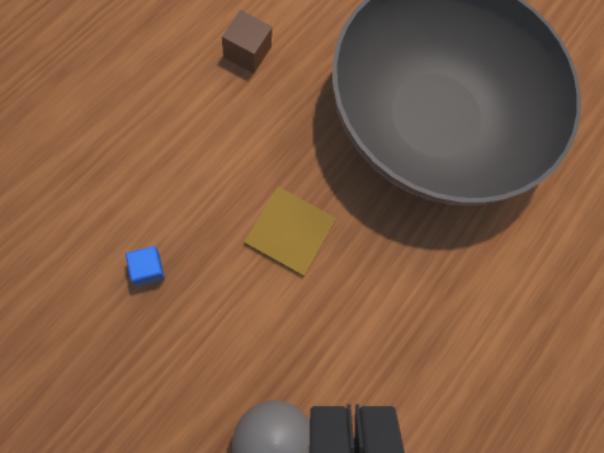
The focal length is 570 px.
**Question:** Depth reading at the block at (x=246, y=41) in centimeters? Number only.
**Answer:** 39.6

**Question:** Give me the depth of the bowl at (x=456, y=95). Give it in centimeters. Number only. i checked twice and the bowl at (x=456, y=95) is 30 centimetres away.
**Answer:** 30

